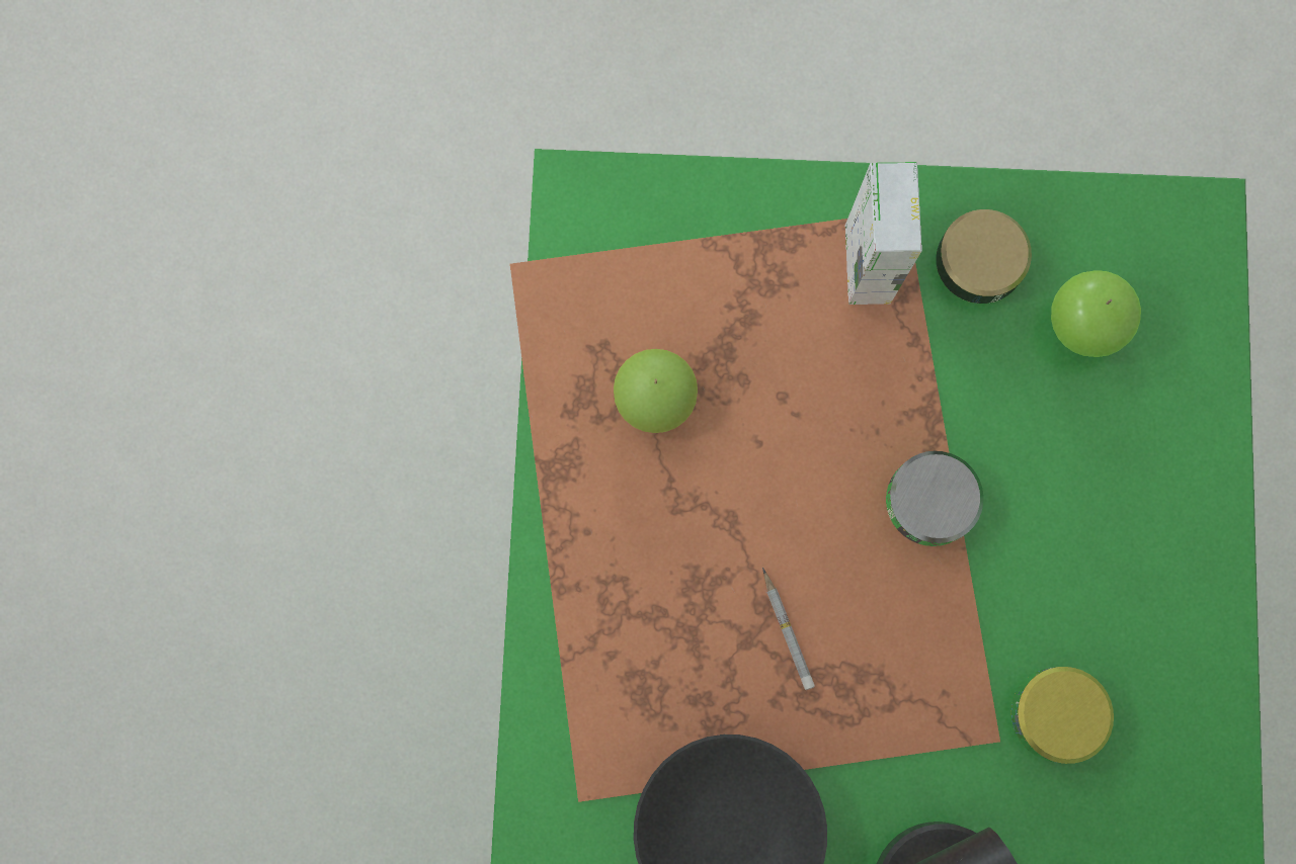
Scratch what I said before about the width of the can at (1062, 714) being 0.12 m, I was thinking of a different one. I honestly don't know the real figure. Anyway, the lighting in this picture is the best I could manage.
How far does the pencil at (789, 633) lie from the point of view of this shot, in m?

1.38 m

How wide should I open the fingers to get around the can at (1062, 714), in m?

0.09 m

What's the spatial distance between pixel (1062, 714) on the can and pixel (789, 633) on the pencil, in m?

0.25 m

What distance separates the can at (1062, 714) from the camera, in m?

1.35 m

